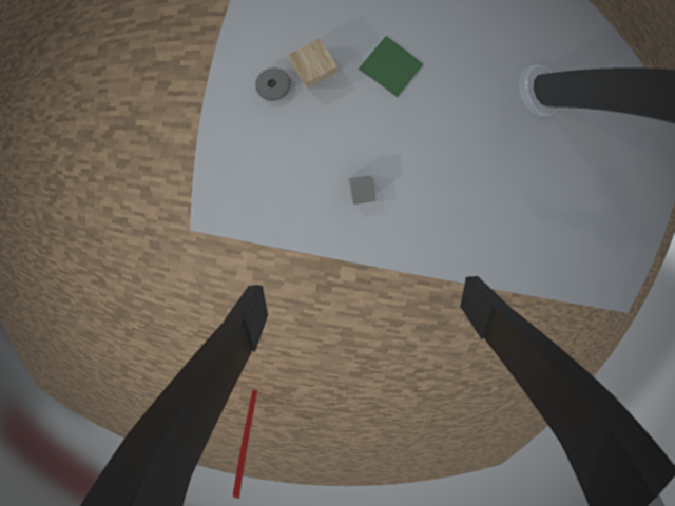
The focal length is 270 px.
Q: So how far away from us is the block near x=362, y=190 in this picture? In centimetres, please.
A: 35.7 centimeters
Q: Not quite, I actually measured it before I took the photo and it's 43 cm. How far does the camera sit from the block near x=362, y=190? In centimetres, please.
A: 43 centimeters
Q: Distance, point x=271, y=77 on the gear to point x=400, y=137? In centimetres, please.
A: 23.7 centimeters
